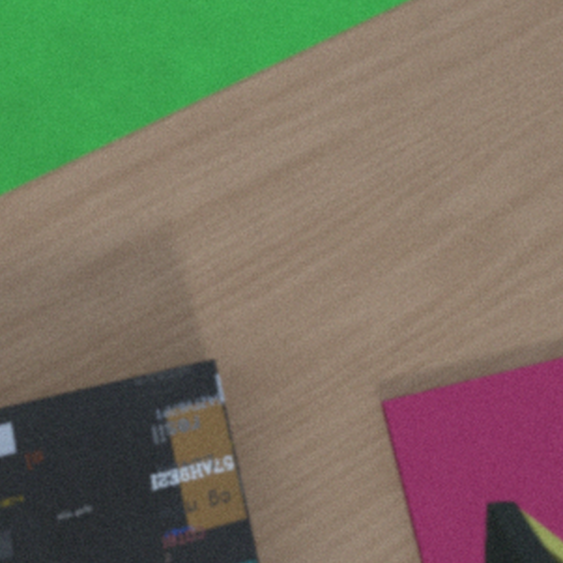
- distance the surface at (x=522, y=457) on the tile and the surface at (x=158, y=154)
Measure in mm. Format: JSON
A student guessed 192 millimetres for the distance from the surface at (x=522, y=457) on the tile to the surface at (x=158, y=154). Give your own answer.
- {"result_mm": 160}
